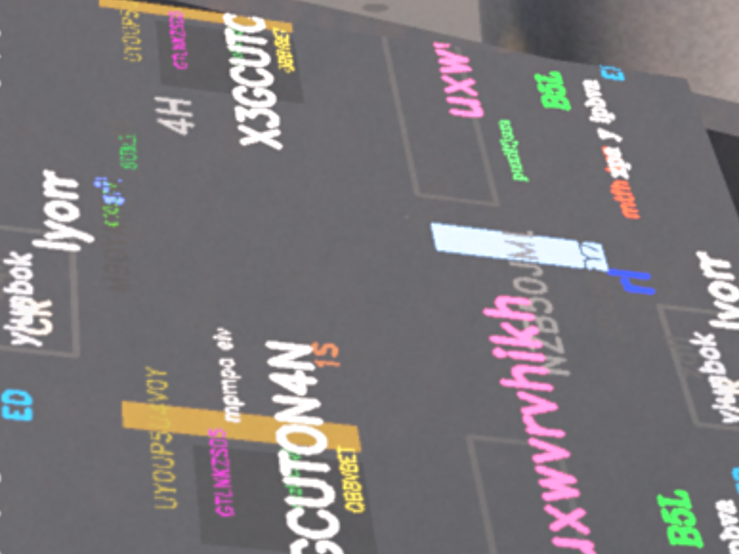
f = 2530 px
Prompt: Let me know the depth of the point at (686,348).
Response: ~0.25 meters

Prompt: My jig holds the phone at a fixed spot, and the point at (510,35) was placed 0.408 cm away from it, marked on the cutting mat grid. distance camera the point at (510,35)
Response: I think there's been a mix-up: it looks like 0.408 meters, not 0.408 cm.

